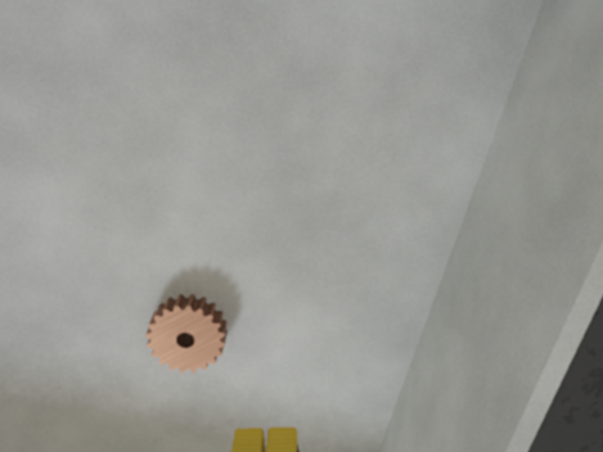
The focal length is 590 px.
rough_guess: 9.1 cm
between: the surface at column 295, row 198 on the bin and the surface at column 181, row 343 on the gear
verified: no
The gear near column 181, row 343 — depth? 22.6 cm.
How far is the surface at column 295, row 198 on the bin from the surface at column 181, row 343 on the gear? 7.1 cm.
